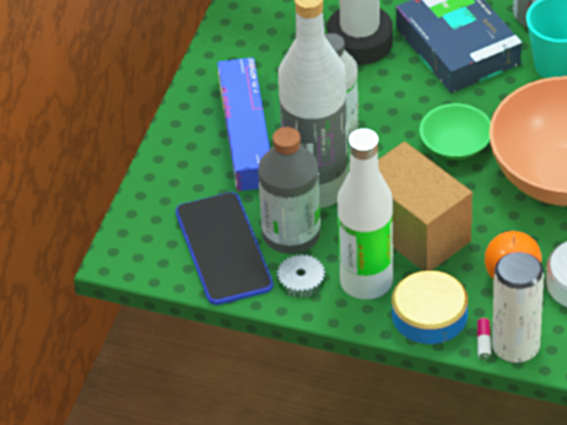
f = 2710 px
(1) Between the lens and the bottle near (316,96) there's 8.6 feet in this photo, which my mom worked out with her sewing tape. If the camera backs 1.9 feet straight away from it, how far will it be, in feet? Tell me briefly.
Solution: Going by the figure you gave, it's 10.5 feet.
